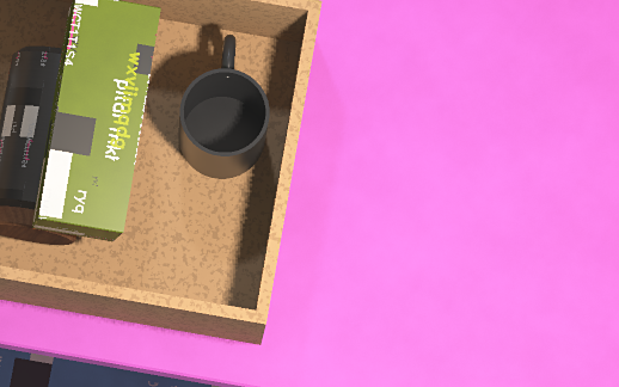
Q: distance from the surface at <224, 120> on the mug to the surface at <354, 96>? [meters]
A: Close to 0.11 meters.
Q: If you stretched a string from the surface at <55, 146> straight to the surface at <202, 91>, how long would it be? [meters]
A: About 0.19 meters.
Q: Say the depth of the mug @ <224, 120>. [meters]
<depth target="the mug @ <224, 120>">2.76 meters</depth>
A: That's 2.76 meters.
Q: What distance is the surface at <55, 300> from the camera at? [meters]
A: It's 2.68 meters away.
